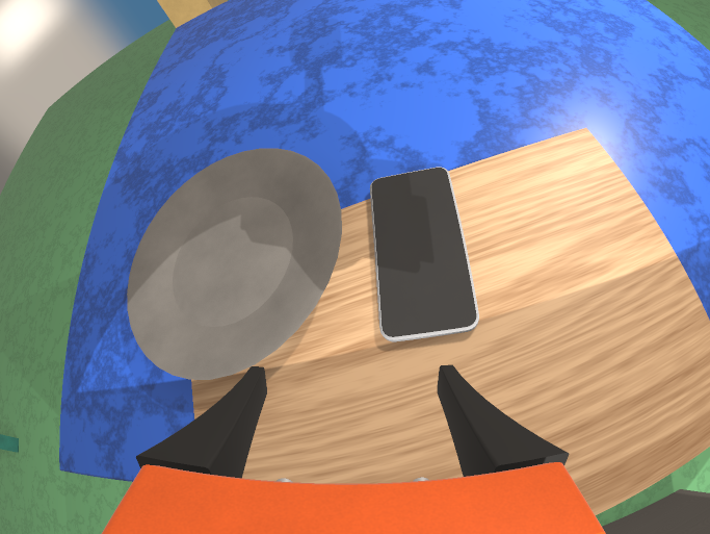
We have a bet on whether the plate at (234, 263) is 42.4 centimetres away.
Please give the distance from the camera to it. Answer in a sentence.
The plate at (234, 263) sits about 34.6 centimetres away.
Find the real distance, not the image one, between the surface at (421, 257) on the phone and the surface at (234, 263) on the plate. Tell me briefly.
Roughly 18 centimetres in a straight line.
